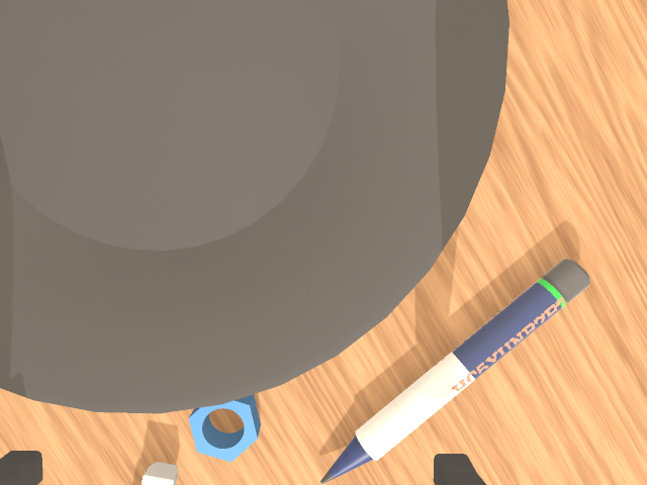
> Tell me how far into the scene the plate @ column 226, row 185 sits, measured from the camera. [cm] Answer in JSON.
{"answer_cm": 12.6}
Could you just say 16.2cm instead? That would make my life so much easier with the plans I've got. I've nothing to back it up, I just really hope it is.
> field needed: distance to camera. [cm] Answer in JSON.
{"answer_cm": 12.6}
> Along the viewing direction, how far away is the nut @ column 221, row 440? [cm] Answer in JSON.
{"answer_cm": 13.2}
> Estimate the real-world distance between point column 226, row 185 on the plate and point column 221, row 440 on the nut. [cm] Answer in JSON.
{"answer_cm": 6.8}
